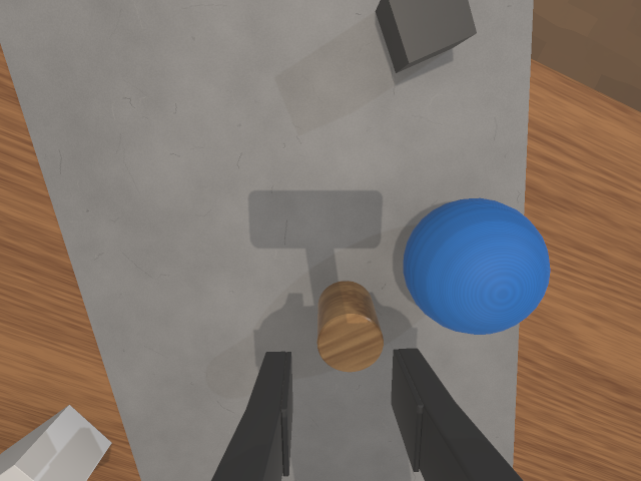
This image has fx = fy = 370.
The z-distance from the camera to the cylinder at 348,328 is 18.5 centimeters.
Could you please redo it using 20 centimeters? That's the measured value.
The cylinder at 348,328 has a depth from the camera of 20 centimeters.
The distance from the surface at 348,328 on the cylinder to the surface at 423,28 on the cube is 15.1 centimeters.
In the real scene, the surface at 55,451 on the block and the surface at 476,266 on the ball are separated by 28.7 centimeters, point to point.
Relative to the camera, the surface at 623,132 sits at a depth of 21.7 centimeters.
